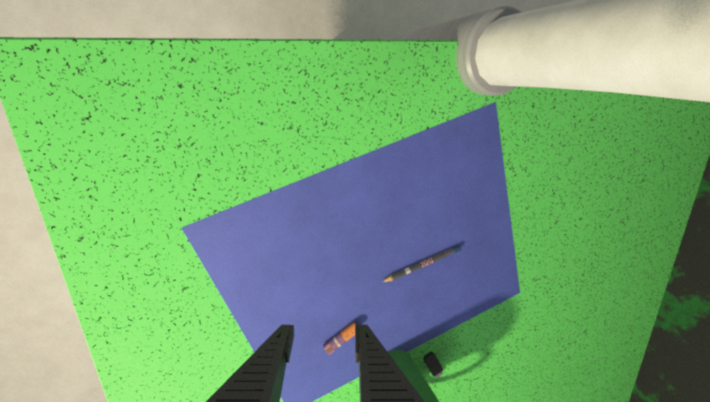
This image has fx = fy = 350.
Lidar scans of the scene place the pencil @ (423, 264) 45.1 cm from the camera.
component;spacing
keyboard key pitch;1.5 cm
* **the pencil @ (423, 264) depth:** 45.1 cm
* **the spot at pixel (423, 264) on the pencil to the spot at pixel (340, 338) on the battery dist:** 14.2 cm
